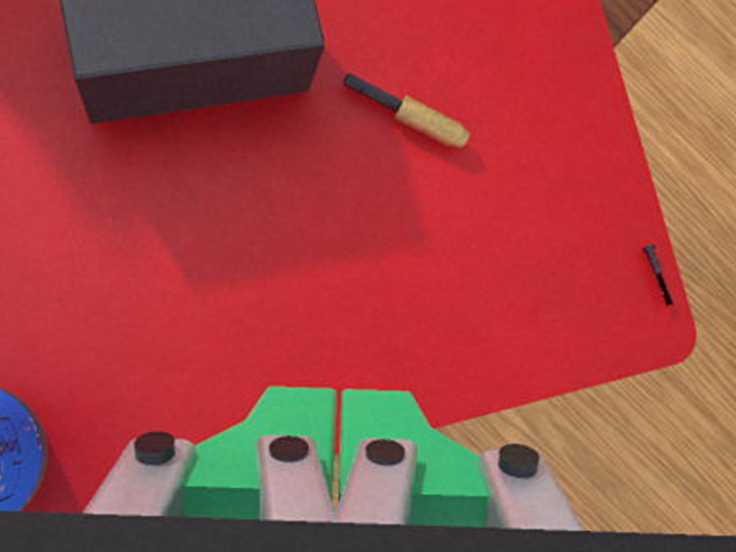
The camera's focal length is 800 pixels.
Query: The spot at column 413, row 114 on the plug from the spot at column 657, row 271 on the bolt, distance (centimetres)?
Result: 14.7 cm
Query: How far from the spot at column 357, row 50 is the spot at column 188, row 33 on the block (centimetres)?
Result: 10.1 cm
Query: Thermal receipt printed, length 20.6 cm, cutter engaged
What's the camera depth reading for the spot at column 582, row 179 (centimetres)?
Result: 41.3 cm
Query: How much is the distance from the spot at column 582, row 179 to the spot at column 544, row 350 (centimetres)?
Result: 9.1 cm
